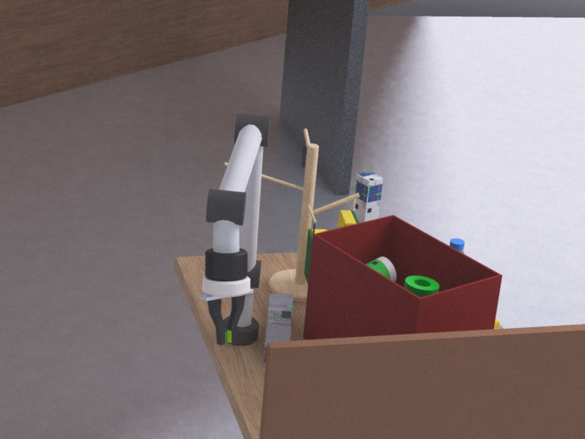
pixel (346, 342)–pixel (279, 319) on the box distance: 1.6 ft
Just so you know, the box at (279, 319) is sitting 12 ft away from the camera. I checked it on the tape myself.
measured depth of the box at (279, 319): 12 ft
